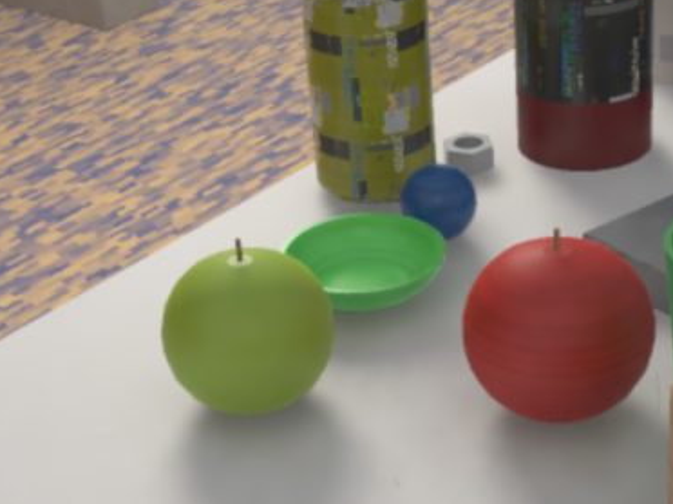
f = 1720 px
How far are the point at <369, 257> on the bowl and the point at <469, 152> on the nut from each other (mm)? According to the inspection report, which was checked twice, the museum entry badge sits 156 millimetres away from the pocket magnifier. 114 millimetres.
